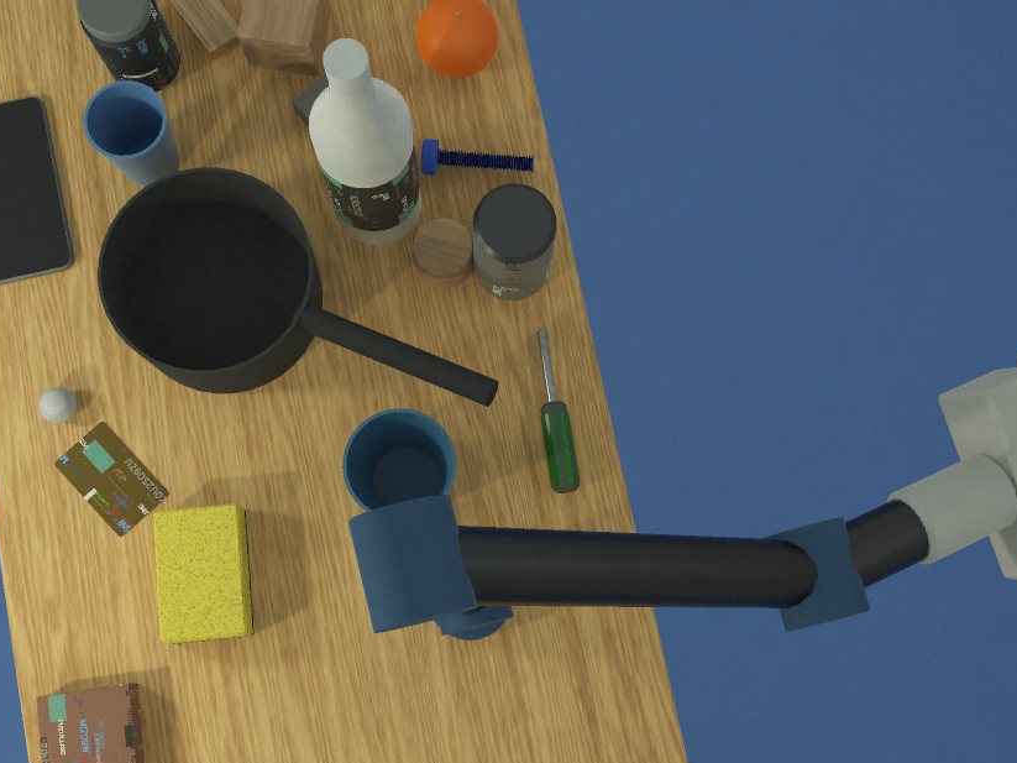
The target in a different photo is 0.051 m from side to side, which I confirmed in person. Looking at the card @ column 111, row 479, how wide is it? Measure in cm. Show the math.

Depth ≈ 120.2 cm
Edge pixels: (87, 500), (135, 457)
Apparent size = sqrt((135 - 87)^2 + (500 - 457)^2) = 64 px
Focal length ≈ 1440 px
True size = depth * apparent size / focal length = 120.2 * 64 / 1440 = 5.3 cm
